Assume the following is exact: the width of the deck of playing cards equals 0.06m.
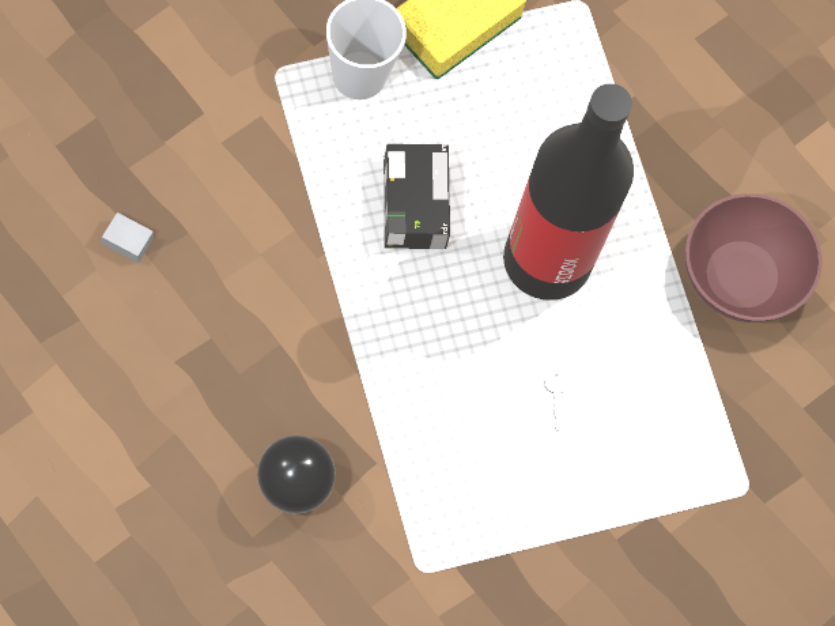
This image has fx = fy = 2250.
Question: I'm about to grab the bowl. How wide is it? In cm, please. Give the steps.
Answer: Distance: about 188.1 cm
Edges: (686, 257), (820, 257)
Size in pixels = 820 - 686 = 134 px
Actual size = distance * size in pixels / focal length = 188.1 * 134 / 2250 = 11.2 cm
